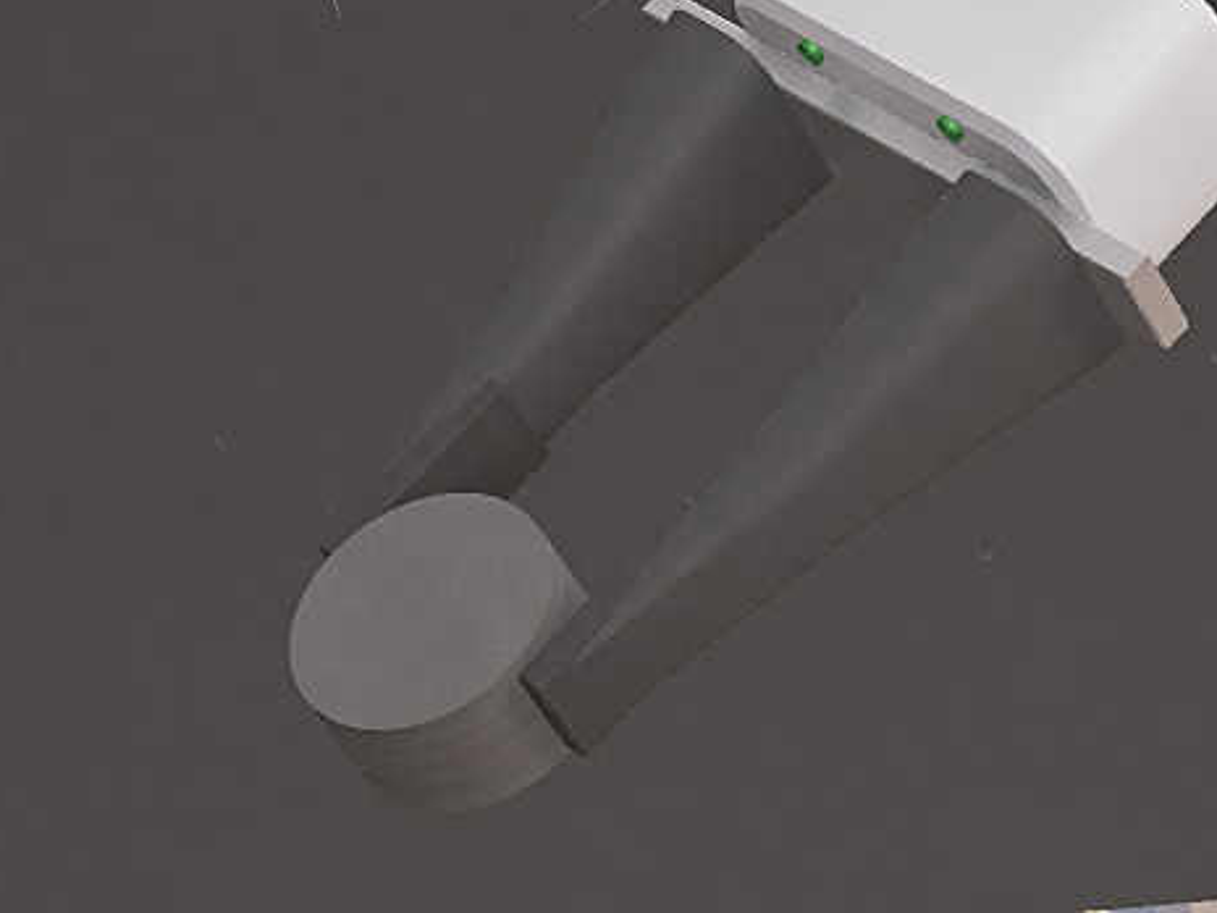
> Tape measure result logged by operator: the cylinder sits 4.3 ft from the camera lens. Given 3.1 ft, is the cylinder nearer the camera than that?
no
